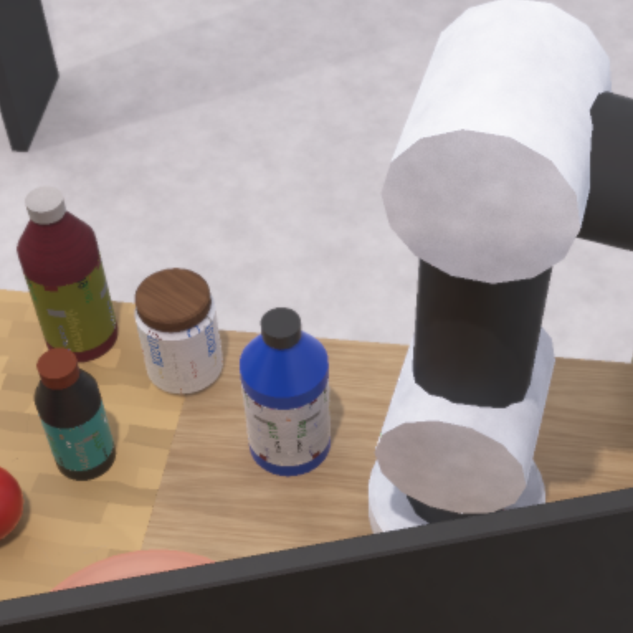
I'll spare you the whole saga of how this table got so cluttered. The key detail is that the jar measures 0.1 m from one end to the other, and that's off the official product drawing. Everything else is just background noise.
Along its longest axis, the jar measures 0.1 m.
